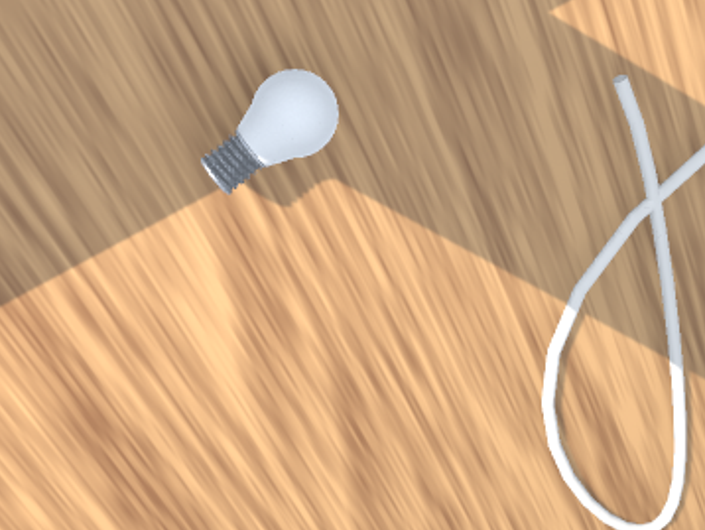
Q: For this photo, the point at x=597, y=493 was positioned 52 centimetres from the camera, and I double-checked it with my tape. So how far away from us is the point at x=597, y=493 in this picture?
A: 52 centimetres
